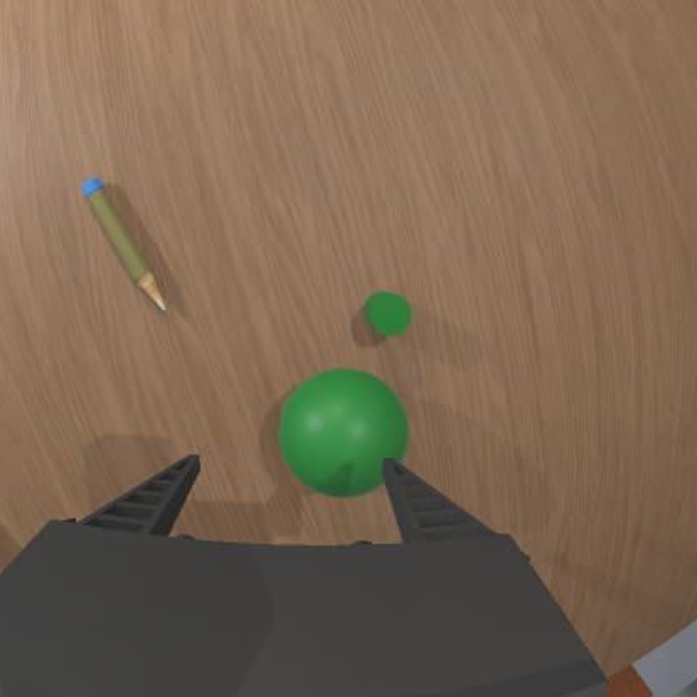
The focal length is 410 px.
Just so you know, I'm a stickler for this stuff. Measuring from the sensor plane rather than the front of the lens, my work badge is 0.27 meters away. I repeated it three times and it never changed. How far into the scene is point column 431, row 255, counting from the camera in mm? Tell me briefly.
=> About 228 millimetres from the camera.
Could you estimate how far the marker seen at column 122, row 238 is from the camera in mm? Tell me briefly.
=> About 197 millimetres.
